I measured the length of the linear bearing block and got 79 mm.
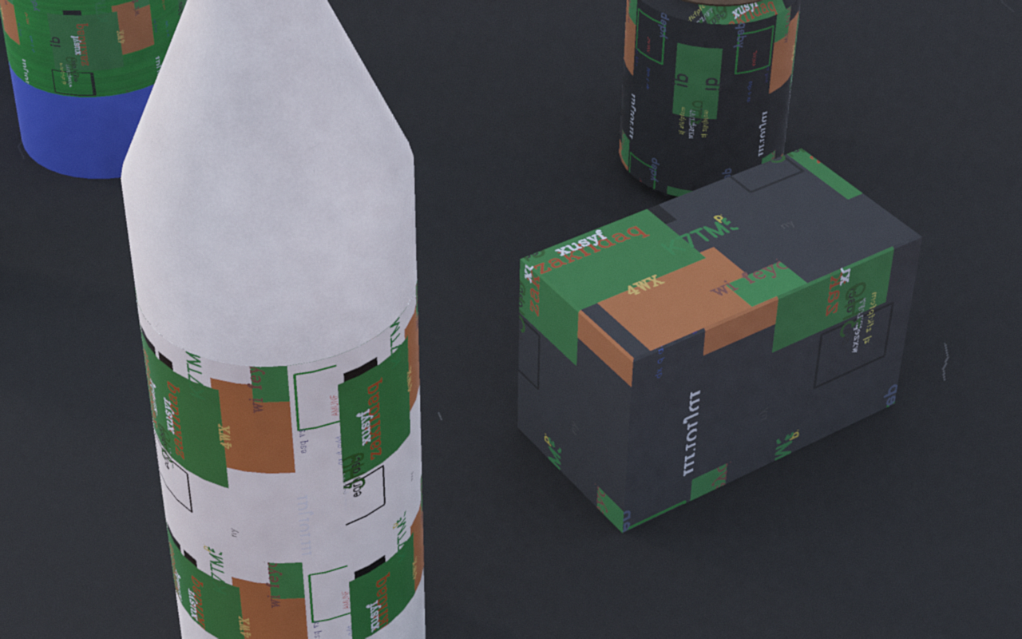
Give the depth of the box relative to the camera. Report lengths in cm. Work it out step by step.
Actual span ≈ 15.3 cm
Edges: (517, 421), (916, 232)
Span in the image = sqrt((916 - 517)^2 + (421 - 232)^2) = 441 px
Focal length ≈ 2050 px
Distance from the camera = focal length * actual span / span in the image = 2050 * 15.3 / 441 = 71.1 cm
